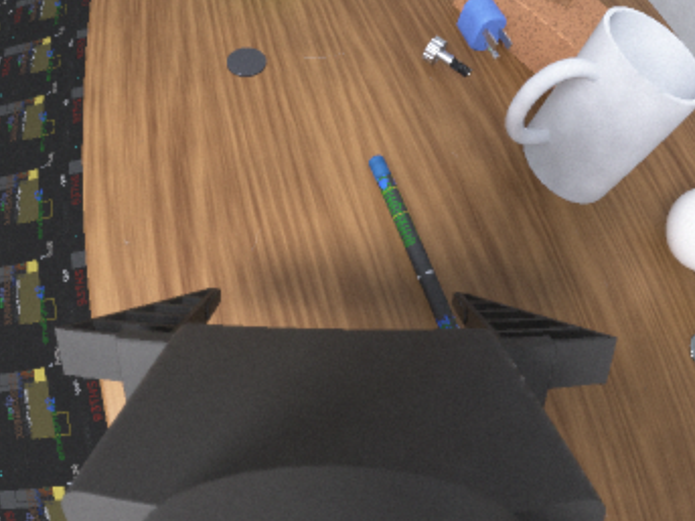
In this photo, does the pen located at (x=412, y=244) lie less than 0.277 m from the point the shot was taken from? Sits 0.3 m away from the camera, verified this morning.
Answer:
no
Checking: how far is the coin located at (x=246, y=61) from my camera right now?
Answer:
0.346 m
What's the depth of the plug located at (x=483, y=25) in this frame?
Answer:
0.361 m
